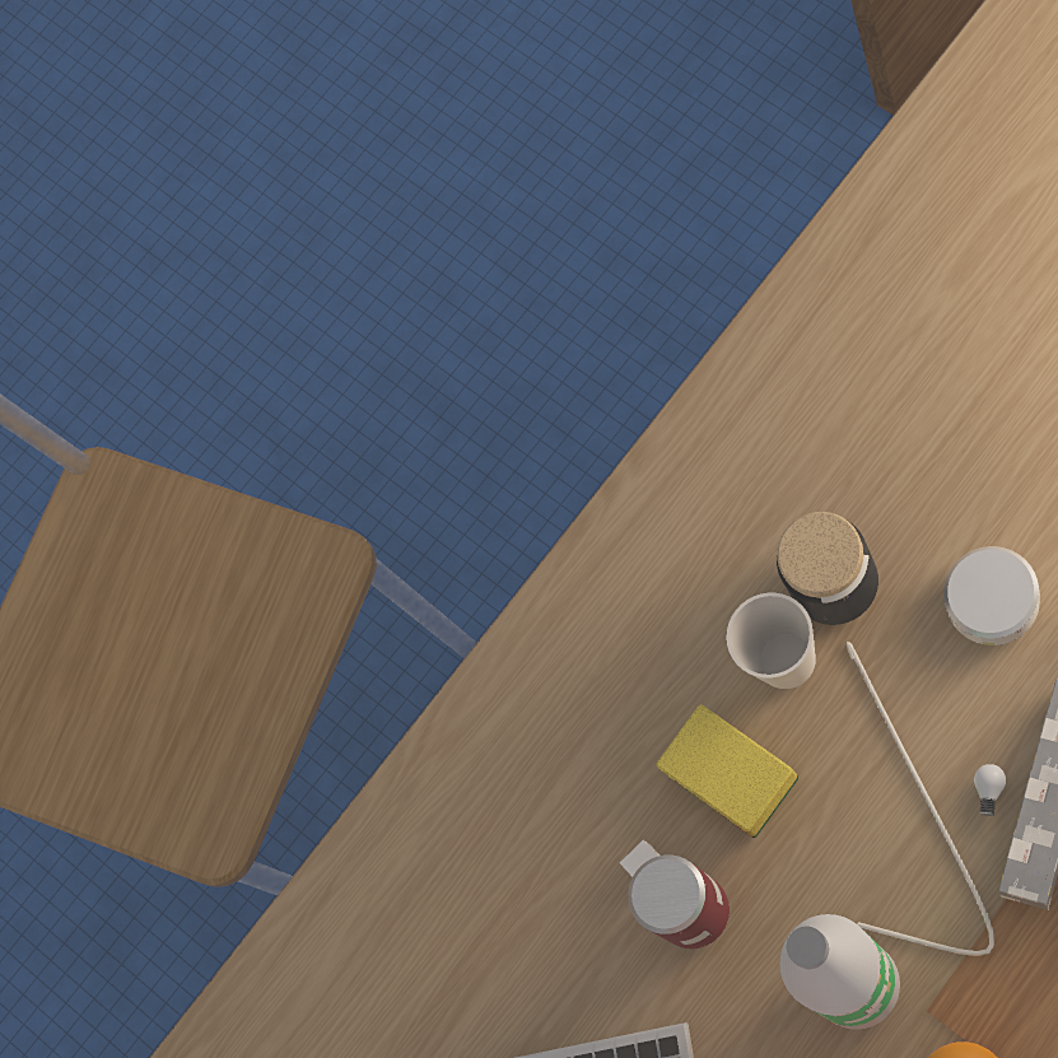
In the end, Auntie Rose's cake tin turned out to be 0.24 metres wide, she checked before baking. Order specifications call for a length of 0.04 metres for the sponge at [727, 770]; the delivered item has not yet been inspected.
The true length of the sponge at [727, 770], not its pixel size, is 0.11 metres.
